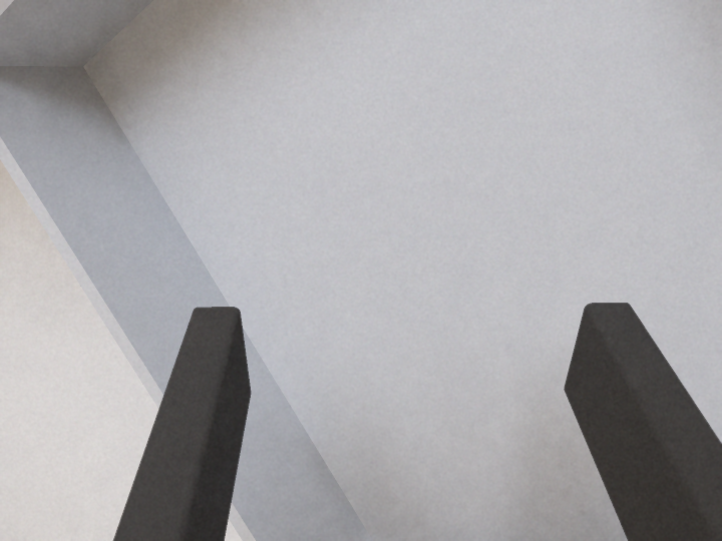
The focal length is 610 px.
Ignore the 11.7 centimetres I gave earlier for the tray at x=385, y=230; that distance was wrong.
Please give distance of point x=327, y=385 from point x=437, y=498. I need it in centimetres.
4.2 centimetres
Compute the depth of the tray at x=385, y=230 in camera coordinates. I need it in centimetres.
14.4 centimetres
